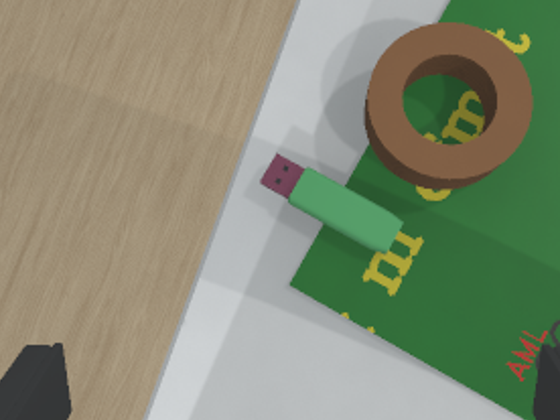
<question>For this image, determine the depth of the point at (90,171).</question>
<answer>107.1 centimeters.</answer>
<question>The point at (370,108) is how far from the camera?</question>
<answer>22.6 centimeters.</answer>
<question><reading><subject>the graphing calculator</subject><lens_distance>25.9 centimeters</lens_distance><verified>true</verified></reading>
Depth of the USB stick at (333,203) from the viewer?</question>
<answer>23.3 centimeters.</answer>
